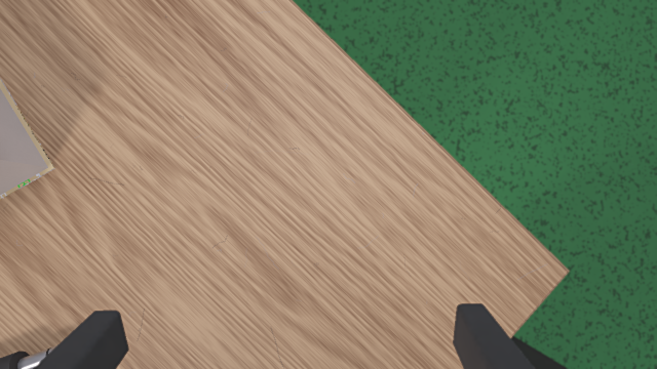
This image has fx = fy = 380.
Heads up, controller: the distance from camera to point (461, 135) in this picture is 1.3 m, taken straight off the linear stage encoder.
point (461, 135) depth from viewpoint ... 1.3 m
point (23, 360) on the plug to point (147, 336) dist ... 0.06 m
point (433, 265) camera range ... 0.22 m
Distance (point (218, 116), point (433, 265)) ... 0.15 m
